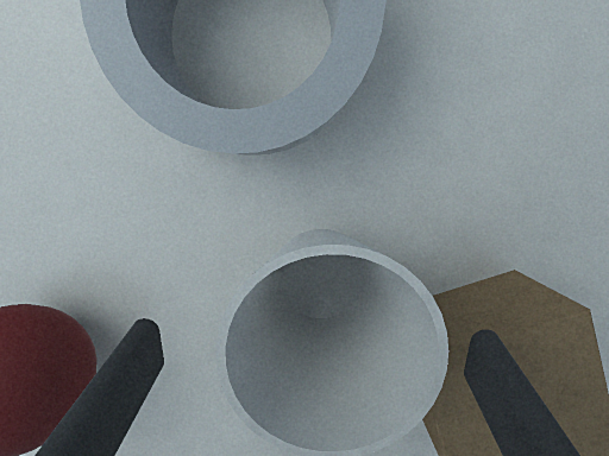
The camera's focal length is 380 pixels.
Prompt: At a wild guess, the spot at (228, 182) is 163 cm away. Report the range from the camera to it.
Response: 19.4 cm

